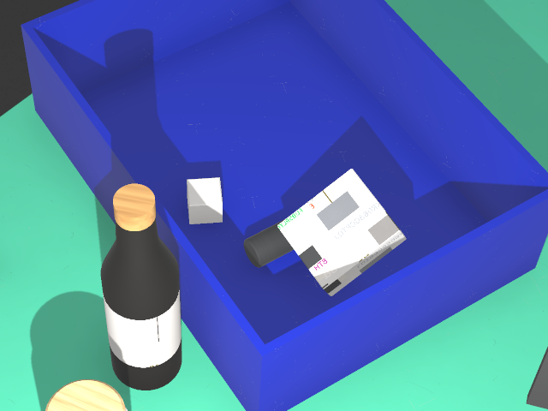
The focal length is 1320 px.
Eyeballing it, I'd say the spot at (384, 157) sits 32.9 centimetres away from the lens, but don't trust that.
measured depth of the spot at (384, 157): 126.1 centimetres.
